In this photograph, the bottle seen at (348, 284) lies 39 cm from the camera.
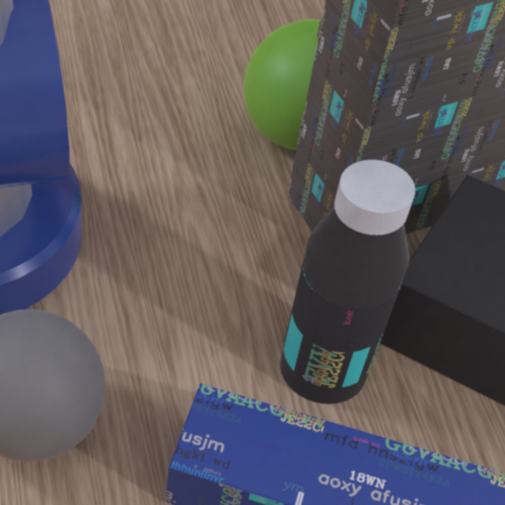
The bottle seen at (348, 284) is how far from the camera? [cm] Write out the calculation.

Distance ≈ 39.0 cm, as given
There's nothing to calculate: the depth is 39.0 cm.
